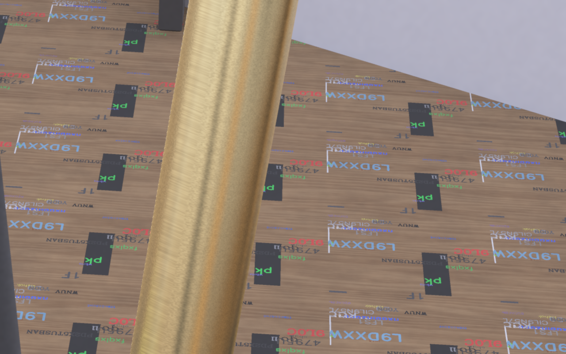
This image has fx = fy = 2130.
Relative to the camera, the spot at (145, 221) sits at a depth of 313 centimetres.
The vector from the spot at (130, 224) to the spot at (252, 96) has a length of 223 centimetres.
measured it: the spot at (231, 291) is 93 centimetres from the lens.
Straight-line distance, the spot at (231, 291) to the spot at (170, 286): 3 centimetres.
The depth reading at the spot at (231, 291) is 93 centimetres.
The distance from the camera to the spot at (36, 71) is 354 centimetres.
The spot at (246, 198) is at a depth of 92 centimetres.
